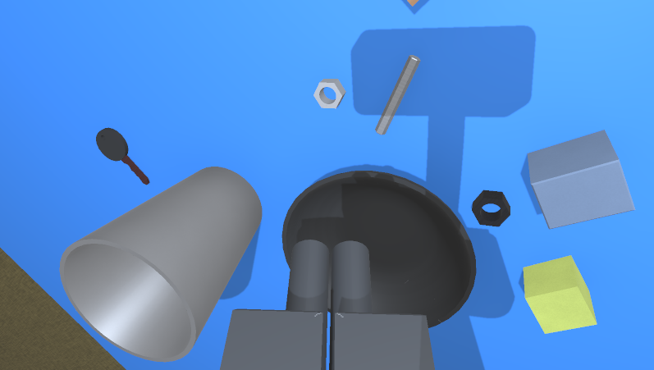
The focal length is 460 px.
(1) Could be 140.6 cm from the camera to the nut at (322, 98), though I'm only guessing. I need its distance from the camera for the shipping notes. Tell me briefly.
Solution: Roughly 28.4 cm.
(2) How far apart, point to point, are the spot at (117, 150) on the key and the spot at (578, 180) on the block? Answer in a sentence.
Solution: That's roughly 32 cm.
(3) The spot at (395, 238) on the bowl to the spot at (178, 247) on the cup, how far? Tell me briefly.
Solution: About 14.4 cm.
